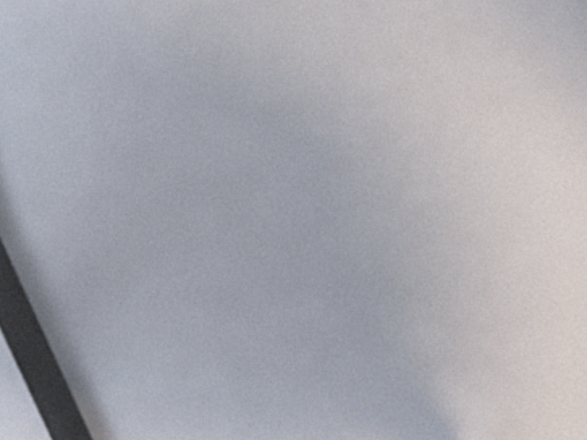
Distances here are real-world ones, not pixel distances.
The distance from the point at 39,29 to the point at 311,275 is 4.9 cm.
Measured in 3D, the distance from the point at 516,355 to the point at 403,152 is 3.1 cm.
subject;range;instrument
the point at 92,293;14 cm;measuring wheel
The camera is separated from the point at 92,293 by 14 cm.
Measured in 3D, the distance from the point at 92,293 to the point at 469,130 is 5.7 cm.
